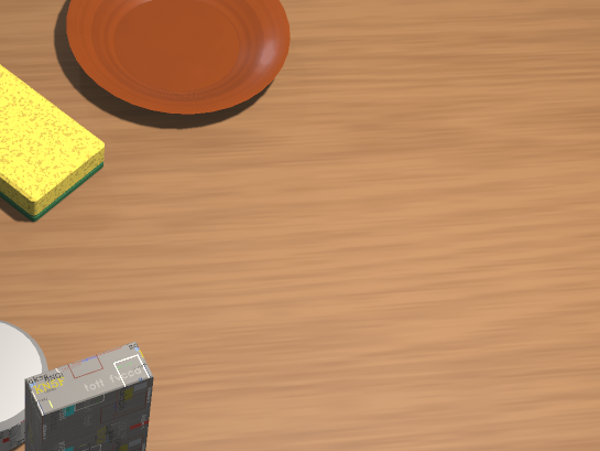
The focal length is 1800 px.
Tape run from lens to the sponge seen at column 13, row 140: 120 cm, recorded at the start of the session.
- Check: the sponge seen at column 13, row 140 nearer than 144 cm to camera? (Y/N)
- Y
